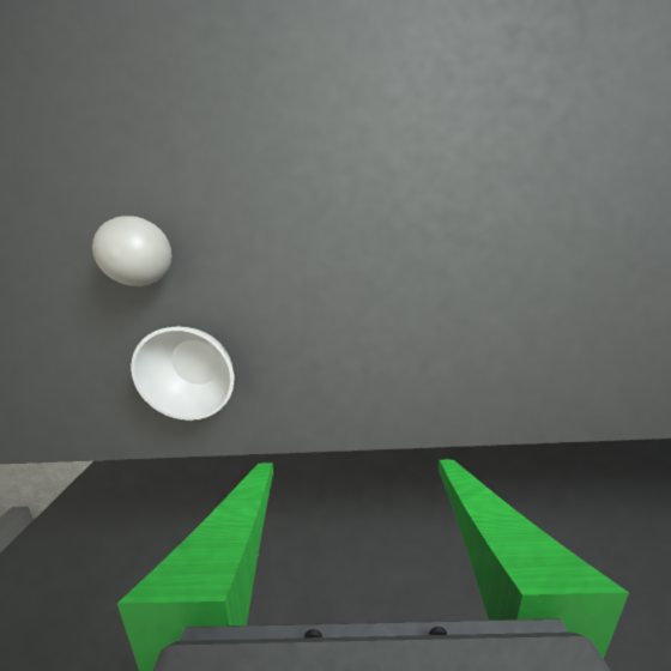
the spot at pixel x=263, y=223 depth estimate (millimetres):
306
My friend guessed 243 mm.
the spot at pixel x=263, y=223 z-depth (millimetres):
306
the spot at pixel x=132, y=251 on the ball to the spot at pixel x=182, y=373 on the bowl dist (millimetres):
134
